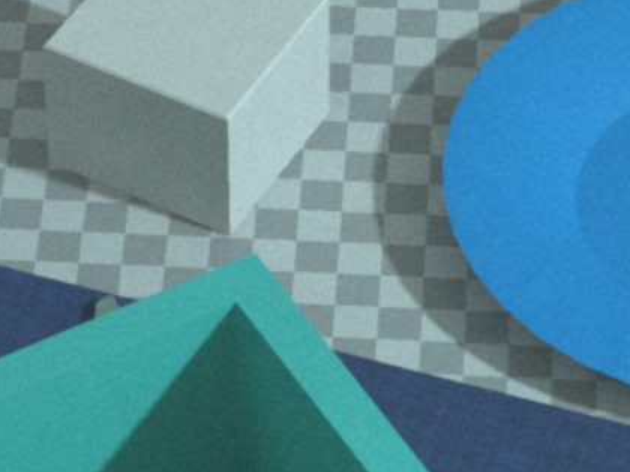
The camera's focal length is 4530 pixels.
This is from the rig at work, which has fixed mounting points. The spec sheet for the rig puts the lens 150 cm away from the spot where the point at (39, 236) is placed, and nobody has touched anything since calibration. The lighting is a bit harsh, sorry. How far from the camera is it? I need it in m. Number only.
1.5

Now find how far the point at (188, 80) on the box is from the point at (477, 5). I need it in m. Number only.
0.147

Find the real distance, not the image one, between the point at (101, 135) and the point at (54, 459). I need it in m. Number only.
0.167

